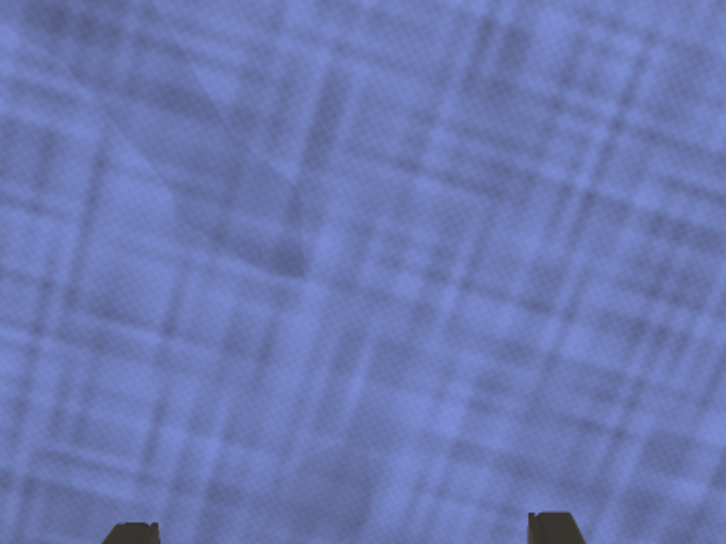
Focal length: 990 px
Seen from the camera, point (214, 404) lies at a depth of 16.3 centimeters.
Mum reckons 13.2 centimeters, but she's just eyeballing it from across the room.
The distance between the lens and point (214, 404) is 16.3 centimeters.
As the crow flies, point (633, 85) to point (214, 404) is 8.2 centimeters.
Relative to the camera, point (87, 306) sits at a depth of 15.8 centimeters.
